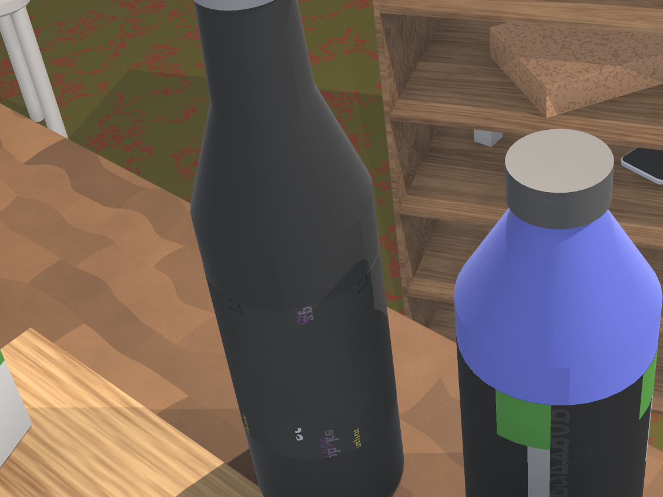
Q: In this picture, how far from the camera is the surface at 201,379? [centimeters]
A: Around 50.3 centimetres.
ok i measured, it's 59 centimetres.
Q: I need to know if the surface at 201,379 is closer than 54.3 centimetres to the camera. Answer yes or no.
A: No.
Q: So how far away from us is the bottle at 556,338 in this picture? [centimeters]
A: Around 38.3 centimetres.
